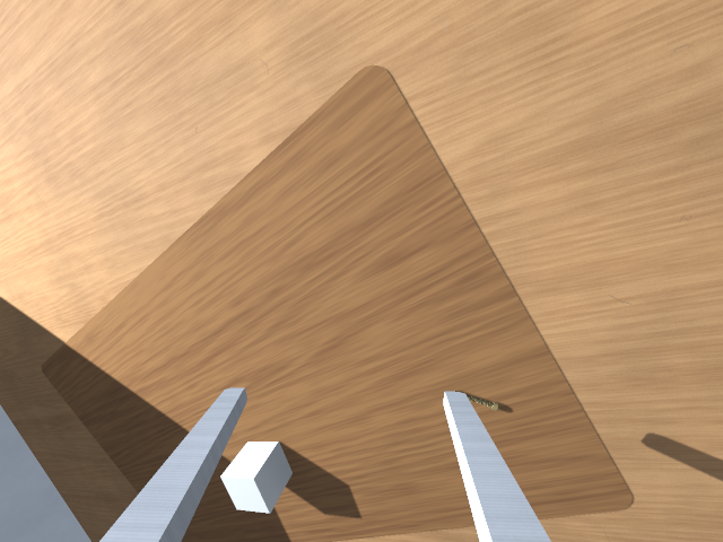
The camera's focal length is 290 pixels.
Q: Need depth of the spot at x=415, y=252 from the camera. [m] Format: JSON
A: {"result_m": 0.155}
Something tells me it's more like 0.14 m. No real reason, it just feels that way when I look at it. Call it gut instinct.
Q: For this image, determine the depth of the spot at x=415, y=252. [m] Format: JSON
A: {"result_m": 0.155}
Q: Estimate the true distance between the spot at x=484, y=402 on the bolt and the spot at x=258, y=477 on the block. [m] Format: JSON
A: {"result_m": 0.167}
